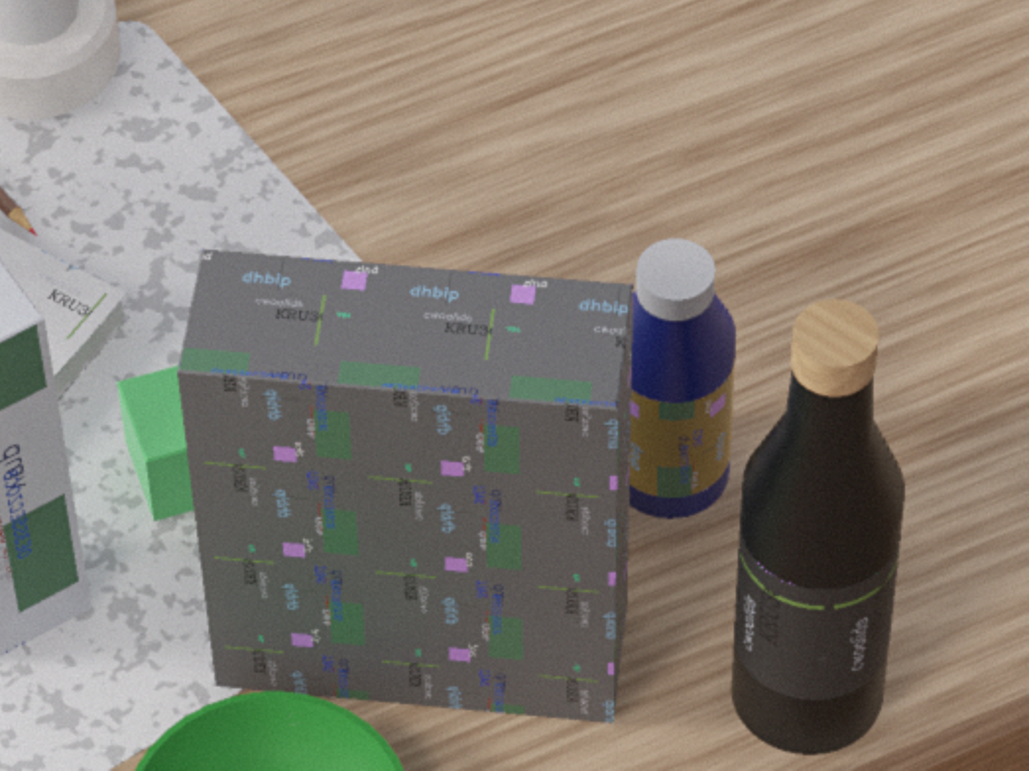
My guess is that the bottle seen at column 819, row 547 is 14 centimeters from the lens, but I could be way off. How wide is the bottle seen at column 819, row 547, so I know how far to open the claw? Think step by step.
Depth: about 154.7 cm
Endpoints: (739, 522), (900, 532)
Apparent size = sqrt((900 - 739)^2 + (532 - 522)^2) = 161 px
Focal length: about 4210 px
Actual size = depth * apparent size / focal length = 154.7 * 161 / 4210 = 5.9 cm
